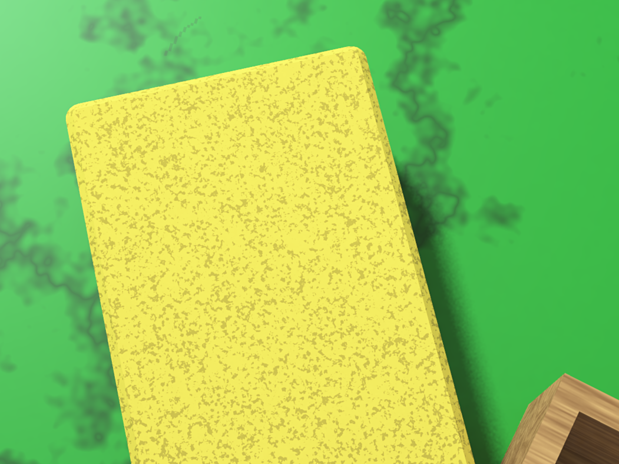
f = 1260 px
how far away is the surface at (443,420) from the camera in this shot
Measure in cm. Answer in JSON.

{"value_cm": 26.4}

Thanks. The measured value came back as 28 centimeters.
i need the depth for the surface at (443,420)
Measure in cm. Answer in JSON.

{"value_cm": 28}

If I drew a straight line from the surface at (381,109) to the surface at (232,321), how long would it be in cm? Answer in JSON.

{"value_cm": 8.9}

